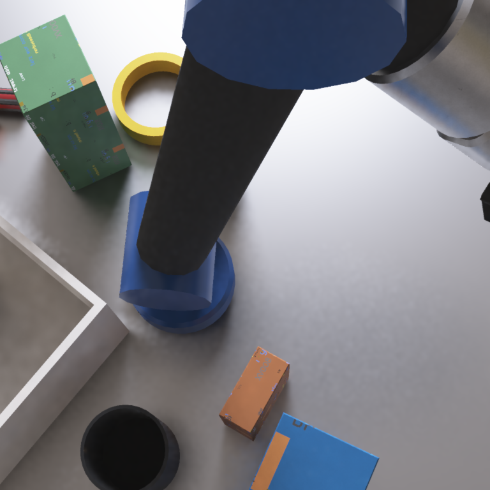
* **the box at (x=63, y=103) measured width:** 7 cm
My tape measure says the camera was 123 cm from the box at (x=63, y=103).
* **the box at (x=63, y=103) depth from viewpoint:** 123 cm
